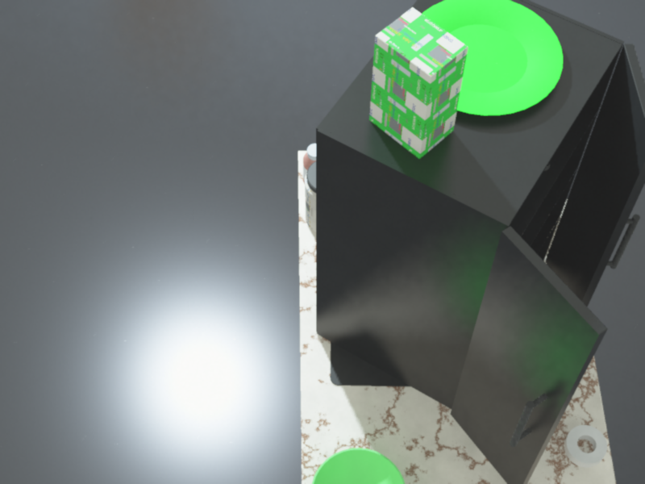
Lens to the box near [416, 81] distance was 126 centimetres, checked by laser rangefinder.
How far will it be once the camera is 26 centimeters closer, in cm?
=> 100 centimeters
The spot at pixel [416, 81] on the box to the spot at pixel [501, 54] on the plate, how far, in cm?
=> About 25 centimeters
